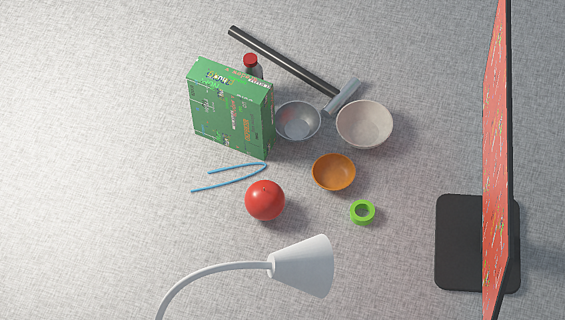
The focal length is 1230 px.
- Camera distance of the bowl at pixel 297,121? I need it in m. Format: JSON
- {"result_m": 2.64}
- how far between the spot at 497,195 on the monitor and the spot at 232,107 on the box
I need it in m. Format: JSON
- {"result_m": 0.62}
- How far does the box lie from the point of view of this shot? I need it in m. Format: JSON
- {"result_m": 2.48}
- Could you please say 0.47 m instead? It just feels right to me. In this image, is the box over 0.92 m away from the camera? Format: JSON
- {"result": true}
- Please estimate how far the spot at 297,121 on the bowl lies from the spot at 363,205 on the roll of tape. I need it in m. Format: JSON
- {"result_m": 0.26}
